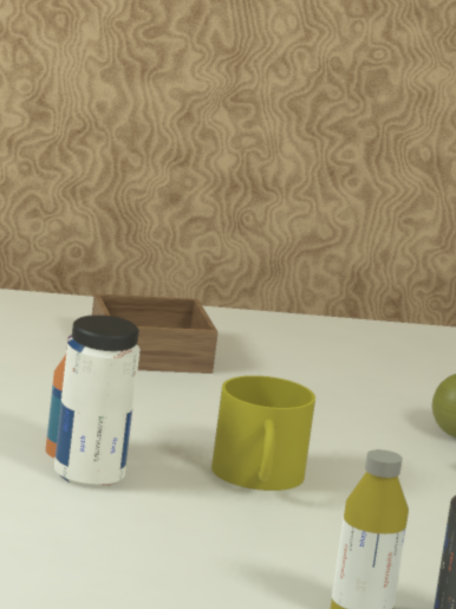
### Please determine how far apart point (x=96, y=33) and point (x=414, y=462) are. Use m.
0.65m.

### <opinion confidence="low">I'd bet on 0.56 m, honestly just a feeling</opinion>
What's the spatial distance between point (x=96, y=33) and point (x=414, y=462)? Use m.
0.65m.

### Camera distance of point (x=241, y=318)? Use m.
3.35m.

